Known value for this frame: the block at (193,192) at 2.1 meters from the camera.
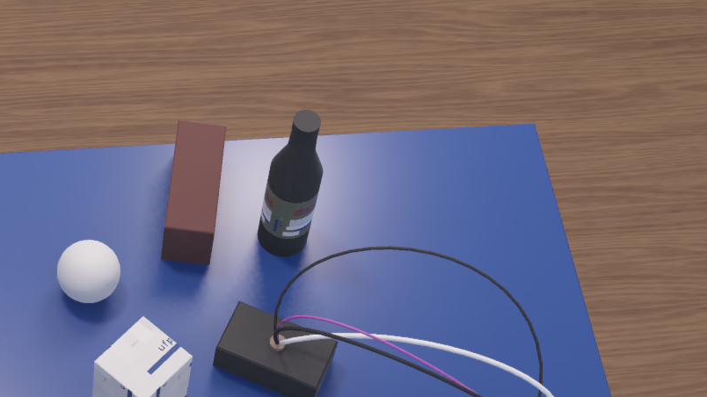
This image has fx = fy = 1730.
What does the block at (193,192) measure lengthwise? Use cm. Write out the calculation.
Depth = 210.0 cm (your figure)
Edges: (185, 262), (202, 124)
Apparent size = √((202 − 185)² + (262 − 124)²) = 139 px
Actual size = depth × apparent size ÷ focal length = 210.0 × 139 ÷ 1730 = 16.9 cm
